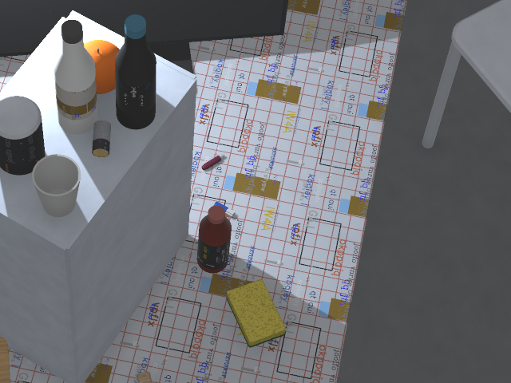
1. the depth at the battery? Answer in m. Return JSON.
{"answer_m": 2.33}
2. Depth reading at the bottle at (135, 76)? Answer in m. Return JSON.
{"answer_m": 2.25}
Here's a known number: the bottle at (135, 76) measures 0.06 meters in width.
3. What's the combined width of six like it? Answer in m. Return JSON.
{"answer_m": 0.36}
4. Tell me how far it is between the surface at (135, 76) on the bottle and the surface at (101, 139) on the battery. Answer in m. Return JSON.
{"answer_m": 0.13}
